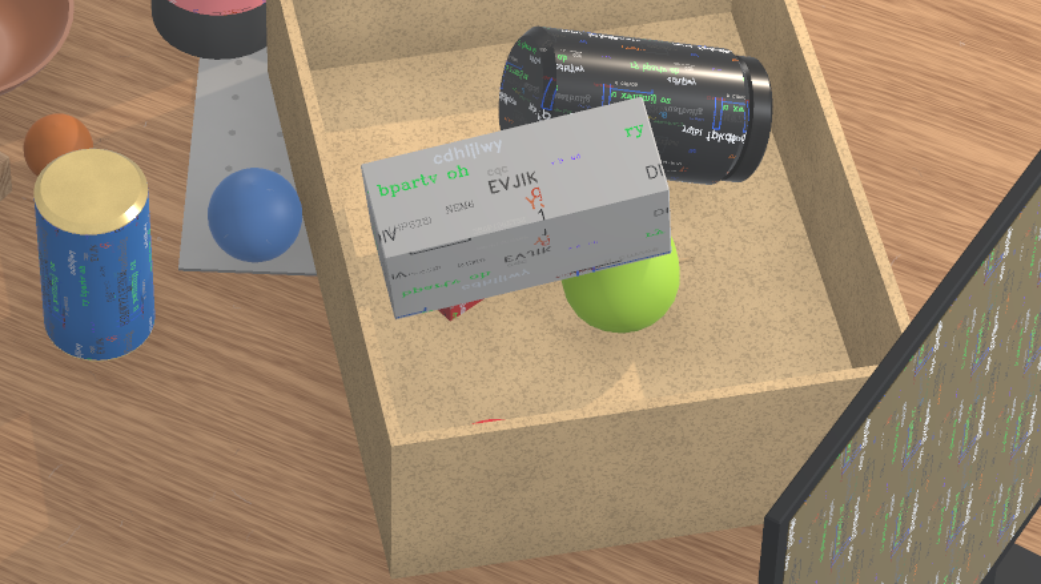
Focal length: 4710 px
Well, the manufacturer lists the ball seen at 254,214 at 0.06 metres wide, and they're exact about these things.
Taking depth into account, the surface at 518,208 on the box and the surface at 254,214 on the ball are 0.22 metres apart.
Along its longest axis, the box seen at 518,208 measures 0.18 metres.
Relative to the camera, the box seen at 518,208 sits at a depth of 2.87 metres.
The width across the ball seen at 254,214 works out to 0.06 metres.
